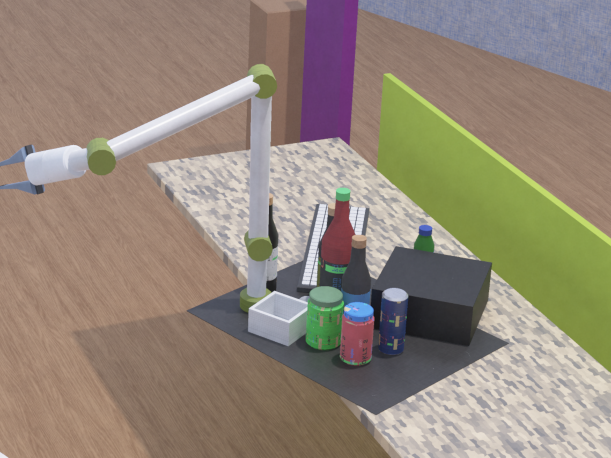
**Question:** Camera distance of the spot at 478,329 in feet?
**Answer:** 11.4

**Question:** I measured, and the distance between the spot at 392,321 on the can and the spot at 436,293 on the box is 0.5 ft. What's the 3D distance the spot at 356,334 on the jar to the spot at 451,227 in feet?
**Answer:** 3.3

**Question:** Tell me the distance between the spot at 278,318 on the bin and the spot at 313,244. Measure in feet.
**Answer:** 1.5

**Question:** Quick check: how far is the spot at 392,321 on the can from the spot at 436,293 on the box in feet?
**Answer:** 0.5

